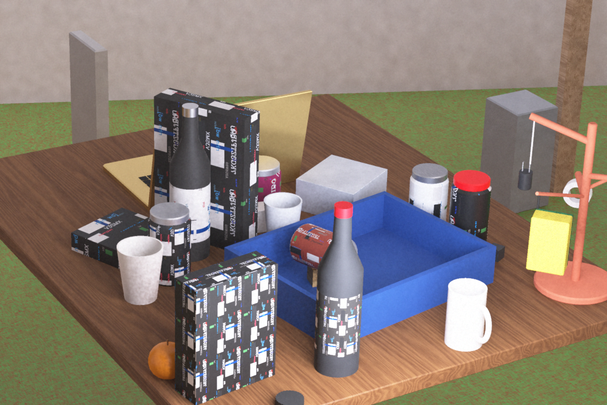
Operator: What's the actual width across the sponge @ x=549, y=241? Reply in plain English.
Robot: Approximately 0.2 feet.
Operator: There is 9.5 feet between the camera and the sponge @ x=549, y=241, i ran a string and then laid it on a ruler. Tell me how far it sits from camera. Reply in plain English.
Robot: 9.5 feet, as you mentioned.
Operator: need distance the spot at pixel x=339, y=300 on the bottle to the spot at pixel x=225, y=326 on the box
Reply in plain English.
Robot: It comes to 0.6 feet.
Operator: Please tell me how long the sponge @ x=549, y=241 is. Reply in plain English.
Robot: It's 0.4 feet long.
